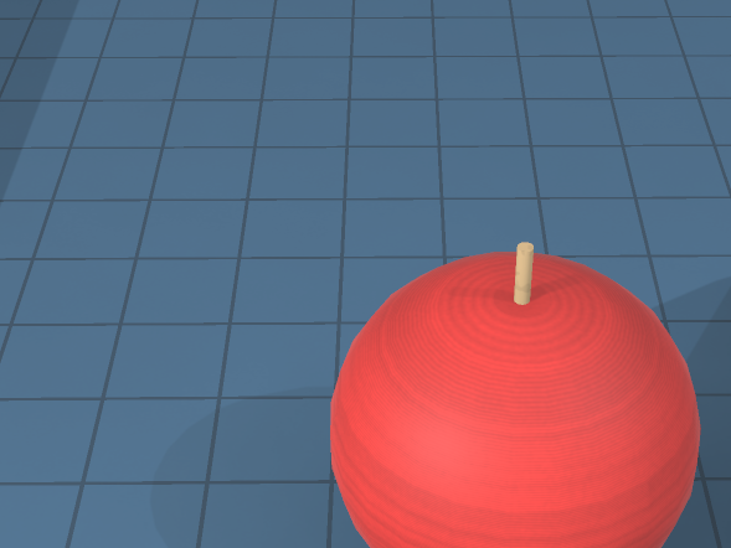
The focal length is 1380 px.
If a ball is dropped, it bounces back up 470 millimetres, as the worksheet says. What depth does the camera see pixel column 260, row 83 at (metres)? 0.38 m
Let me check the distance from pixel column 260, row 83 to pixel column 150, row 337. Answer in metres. 0.109 m
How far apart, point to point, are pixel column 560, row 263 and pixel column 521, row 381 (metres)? 0.03 m
